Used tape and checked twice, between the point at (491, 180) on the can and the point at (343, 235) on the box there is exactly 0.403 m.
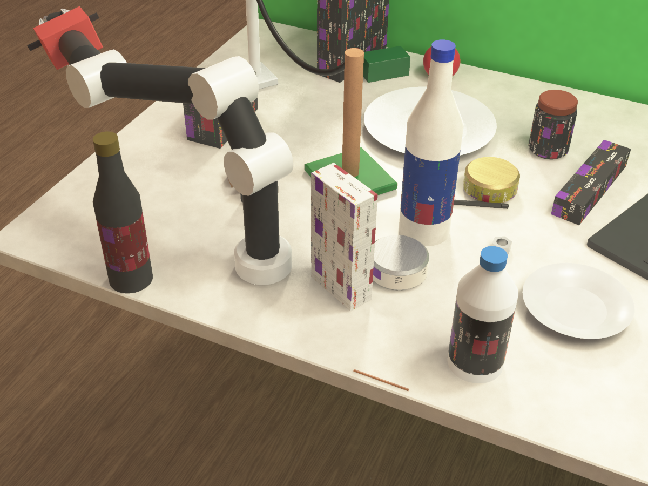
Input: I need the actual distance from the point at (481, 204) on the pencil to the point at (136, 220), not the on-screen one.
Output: 0.621 m
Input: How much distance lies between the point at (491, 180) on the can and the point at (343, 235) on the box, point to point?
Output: 0.403 m
